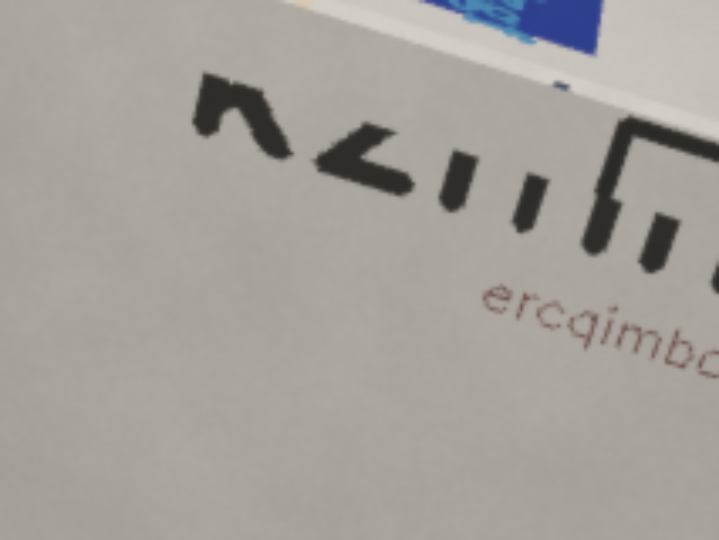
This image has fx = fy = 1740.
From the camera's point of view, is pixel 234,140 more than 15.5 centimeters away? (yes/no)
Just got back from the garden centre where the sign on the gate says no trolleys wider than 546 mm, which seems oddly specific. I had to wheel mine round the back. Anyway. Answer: no
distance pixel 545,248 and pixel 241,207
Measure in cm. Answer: 2
